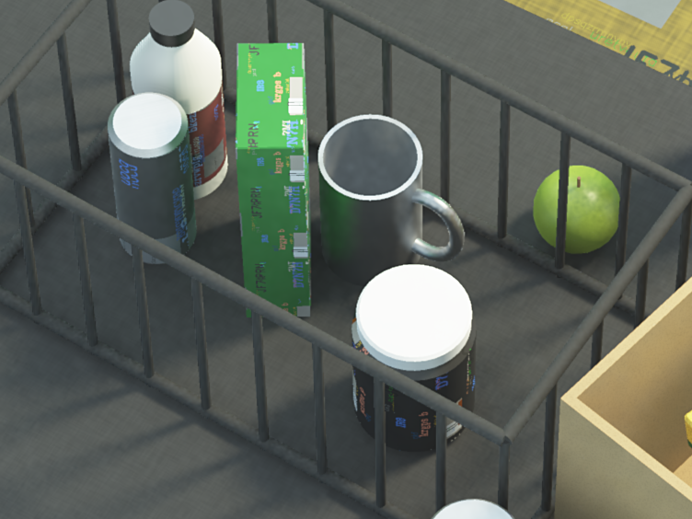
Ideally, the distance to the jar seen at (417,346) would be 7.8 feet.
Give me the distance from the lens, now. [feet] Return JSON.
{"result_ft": 8.7}
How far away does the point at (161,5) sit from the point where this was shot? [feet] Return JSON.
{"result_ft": 8.9}
